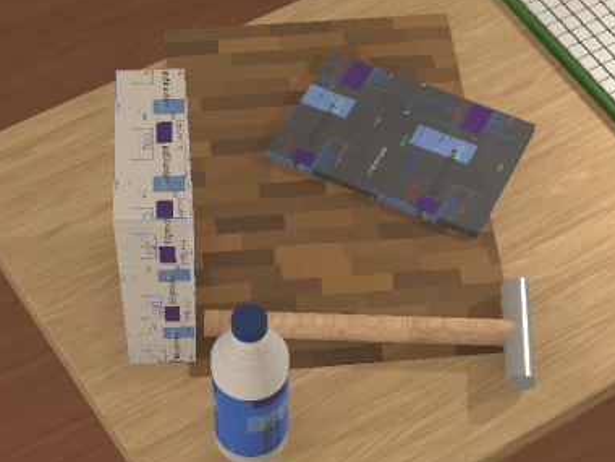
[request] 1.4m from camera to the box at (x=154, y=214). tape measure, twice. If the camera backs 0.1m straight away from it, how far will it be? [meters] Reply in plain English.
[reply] Going by the figure you gave, it's 1.5m.
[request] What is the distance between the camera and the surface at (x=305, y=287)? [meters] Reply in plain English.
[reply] The depth is 1.6m.
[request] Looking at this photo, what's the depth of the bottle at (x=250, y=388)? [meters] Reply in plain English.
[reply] It's 1.4m away.
